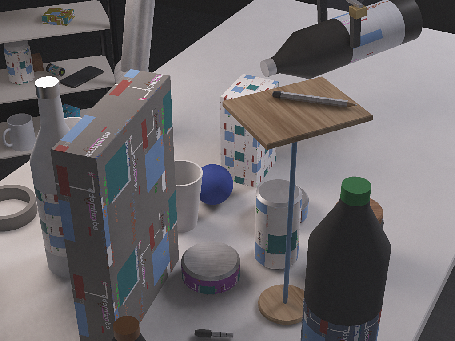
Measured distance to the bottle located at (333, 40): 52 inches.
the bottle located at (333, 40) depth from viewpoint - 52 inches.
